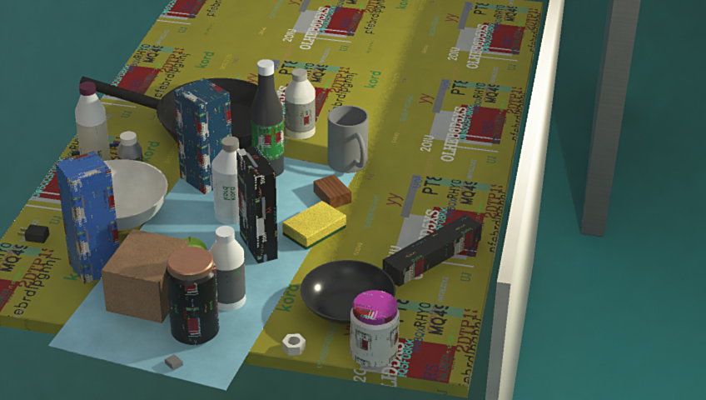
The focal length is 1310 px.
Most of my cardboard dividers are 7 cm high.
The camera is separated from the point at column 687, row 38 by 462 cm.
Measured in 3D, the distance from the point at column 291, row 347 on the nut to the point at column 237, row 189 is 37 cm.
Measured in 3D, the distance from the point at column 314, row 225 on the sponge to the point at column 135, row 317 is 37 cm.
